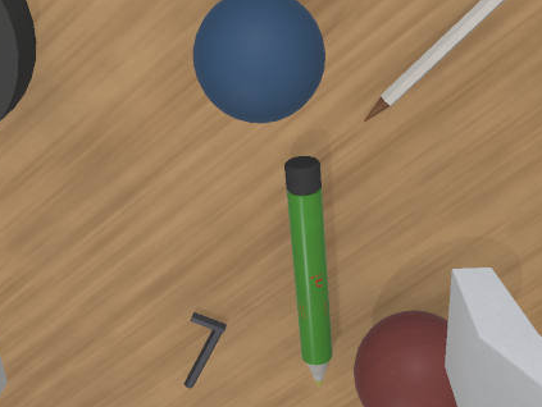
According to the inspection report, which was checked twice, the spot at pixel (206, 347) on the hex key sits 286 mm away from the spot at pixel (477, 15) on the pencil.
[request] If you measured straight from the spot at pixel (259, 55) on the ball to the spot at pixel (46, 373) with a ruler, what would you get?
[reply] 312 mm
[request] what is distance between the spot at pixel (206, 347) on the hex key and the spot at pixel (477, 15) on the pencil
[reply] 286 mm
